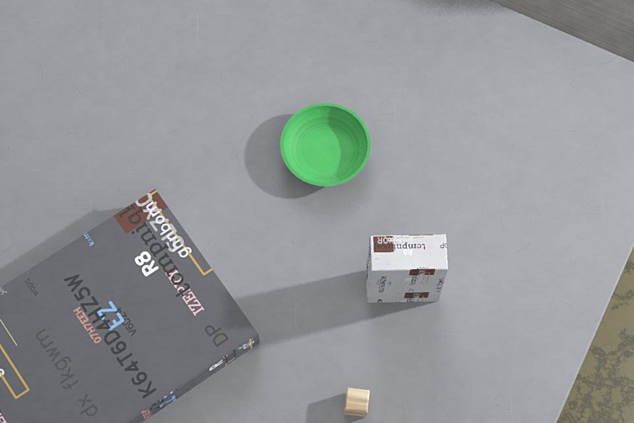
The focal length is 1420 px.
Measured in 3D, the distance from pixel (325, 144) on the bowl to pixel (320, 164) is 0.02 m.
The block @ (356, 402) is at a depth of 1.26 m.
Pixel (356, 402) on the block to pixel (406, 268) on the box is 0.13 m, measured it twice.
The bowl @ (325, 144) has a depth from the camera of 1.34 m.
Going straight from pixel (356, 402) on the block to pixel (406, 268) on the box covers 0.13 m.
